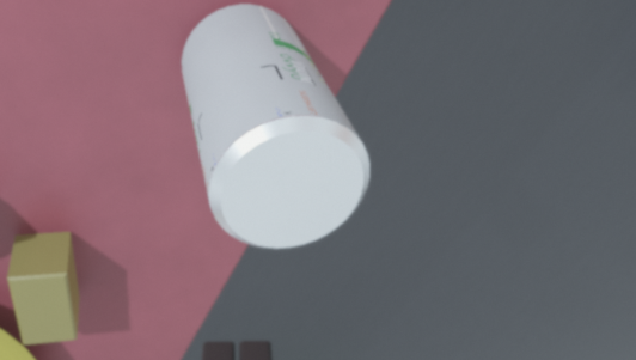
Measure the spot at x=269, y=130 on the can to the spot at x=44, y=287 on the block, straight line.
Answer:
20.4 cm
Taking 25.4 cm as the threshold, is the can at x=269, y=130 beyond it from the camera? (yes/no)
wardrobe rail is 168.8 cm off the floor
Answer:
no
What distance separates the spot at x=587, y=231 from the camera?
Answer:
205.4 cm
